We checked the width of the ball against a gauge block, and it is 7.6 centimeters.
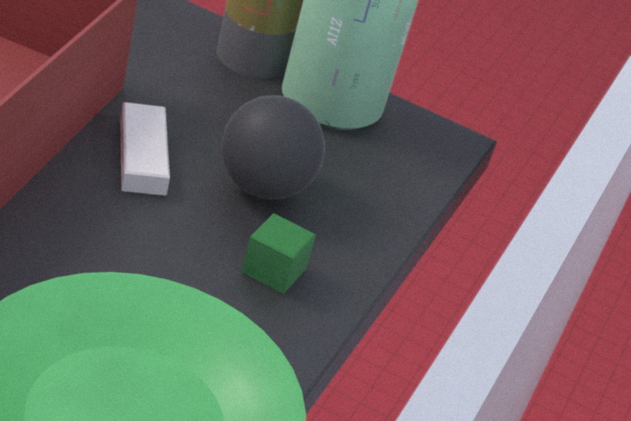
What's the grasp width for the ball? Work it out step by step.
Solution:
True size = 7.6 cm (your figure)
So the width is 7.6 cm.
